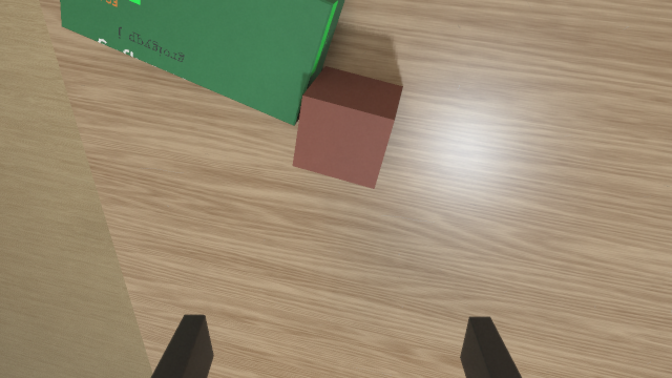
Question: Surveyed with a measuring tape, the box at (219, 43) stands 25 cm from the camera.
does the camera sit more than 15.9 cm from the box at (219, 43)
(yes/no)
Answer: yes

